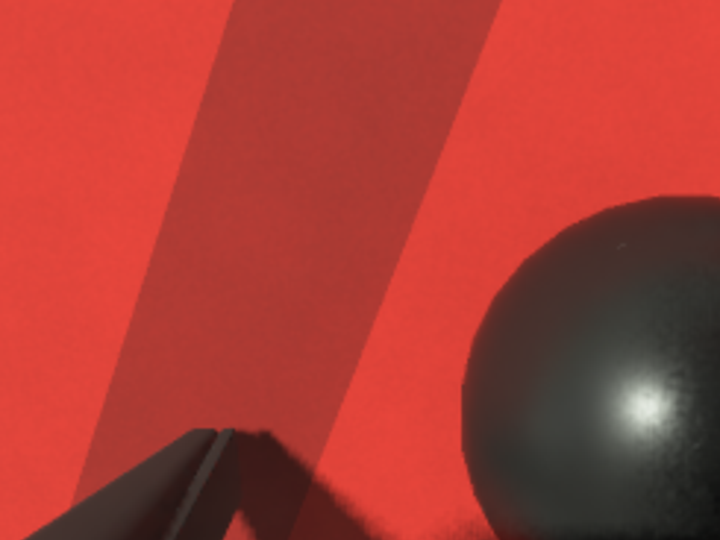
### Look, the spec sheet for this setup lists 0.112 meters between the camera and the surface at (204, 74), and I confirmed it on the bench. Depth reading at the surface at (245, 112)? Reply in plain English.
The depth is 0.113 meters.

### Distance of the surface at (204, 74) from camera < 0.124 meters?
Yes

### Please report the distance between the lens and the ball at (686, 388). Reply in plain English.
The depth is 0.074 meters.

